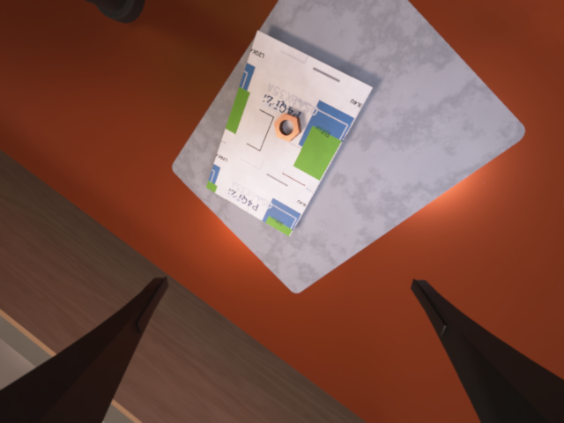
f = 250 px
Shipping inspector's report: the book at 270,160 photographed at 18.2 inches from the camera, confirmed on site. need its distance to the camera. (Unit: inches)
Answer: You said it's 18.2 inches.
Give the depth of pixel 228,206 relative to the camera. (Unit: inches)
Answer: The depth is 22.1 inches.
